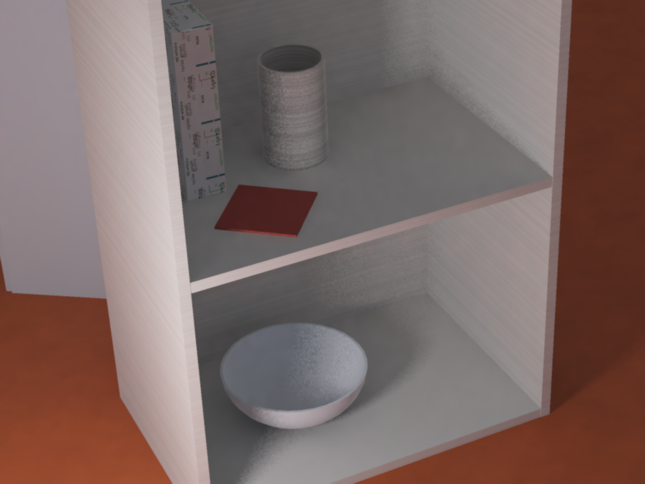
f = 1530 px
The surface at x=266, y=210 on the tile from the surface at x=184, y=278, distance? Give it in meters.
0.14 metres
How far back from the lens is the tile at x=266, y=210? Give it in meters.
1.47 metres
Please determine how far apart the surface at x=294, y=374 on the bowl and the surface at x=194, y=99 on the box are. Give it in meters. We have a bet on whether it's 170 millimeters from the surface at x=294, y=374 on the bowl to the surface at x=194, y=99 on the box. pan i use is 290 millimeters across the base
0.41 metres
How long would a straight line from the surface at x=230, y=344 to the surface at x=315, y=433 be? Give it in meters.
0.18 metres
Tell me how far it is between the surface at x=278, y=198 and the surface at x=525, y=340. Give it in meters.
0.35 metres
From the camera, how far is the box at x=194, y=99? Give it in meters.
1.44 metres
